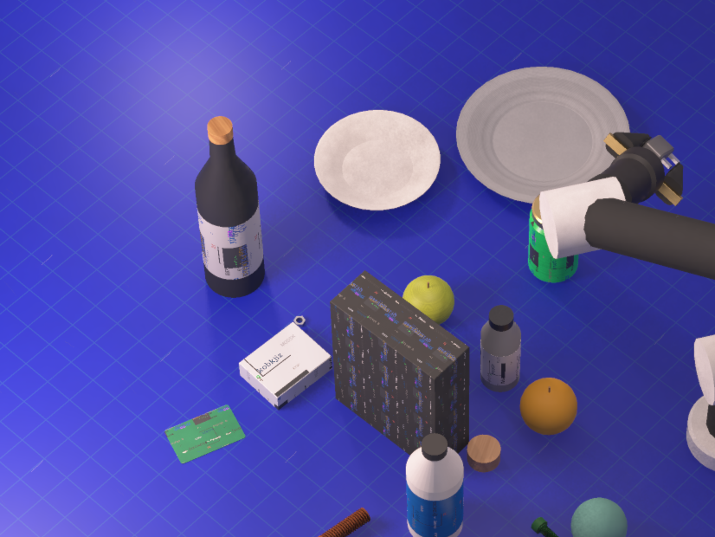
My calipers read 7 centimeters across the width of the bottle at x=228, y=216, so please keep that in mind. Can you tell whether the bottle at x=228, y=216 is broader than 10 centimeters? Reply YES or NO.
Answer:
NO
